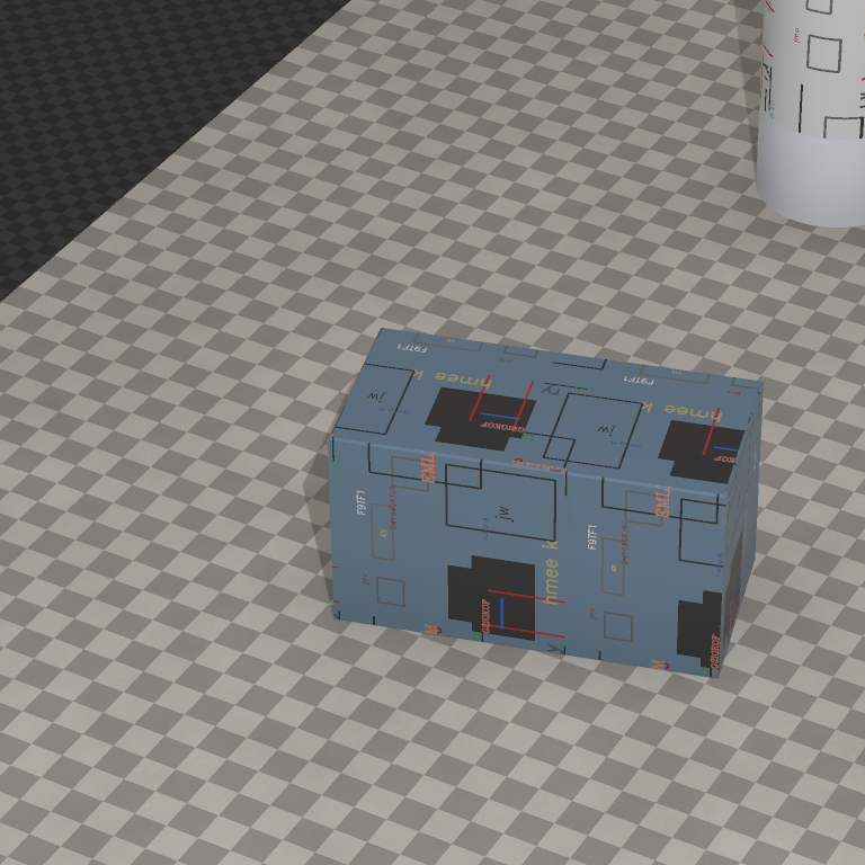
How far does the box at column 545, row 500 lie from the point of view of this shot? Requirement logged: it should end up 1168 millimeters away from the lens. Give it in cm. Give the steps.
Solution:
True size ≈ 9.7 cm
Opposite edges: (520, 646), (562, 354)
Size in the image = √((562 - 520)² + (646 - 354)²) = 295 px
Focal length ≈ 3710 px
Distance from the camera = focal length · true size / size in the image = 3710 · 9.7 / 295 = 122.0 cm
